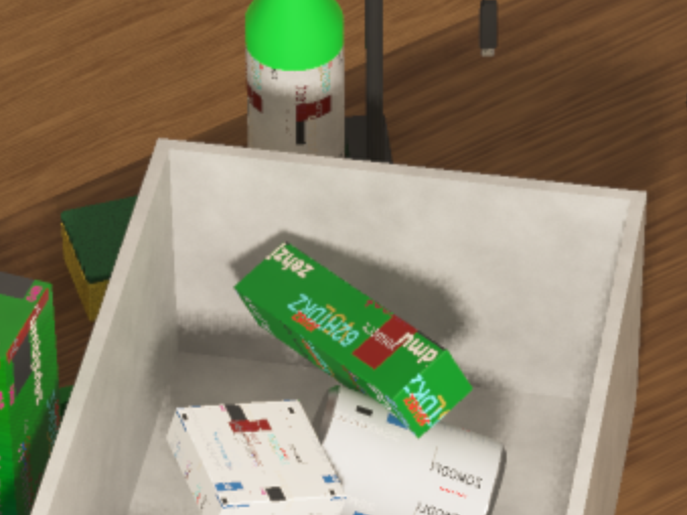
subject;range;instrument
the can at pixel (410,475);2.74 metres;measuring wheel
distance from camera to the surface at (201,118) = 4.57 metres
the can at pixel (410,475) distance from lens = 2.74 metres
